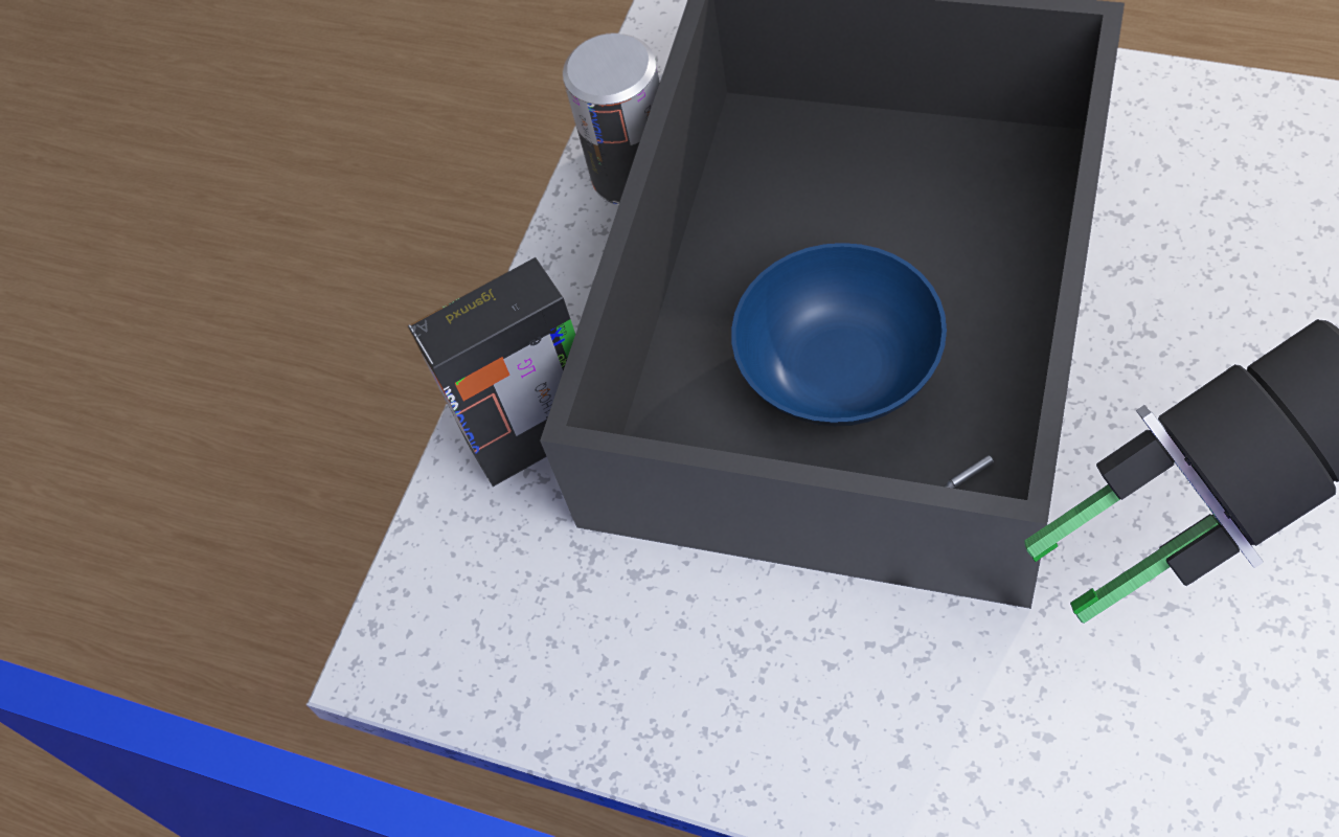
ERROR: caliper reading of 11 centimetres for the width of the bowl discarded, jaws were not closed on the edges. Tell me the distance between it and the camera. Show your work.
Actual size: about 13.7 cm
Opposite edges: (768, 403), (908, 264)
Apparent size = sqrt((908 - 768)^2 + (403 - 264)^2) = 197 px
Focal length: about 1500 px
Distance = focal length * actual size / apparent size = 1500 * 13.7 / 197 = 104.3 cm
